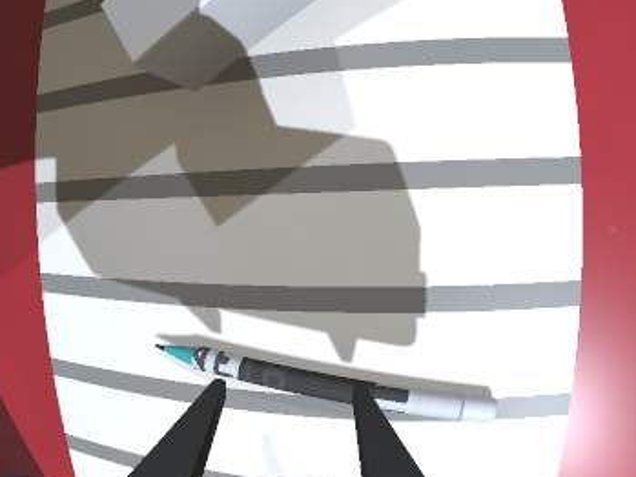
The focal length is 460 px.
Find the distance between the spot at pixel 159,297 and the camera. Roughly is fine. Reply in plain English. Seen from the camera, the spot at pixel 159,297 lies at a depth of 18 centimetres.
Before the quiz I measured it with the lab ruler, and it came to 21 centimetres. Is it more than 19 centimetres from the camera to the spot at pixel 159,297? yes
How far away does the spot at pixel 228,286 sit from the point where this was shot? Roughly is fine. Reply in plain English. The camera is separated from the spot at pixel 228,286 by 20 centimetres.
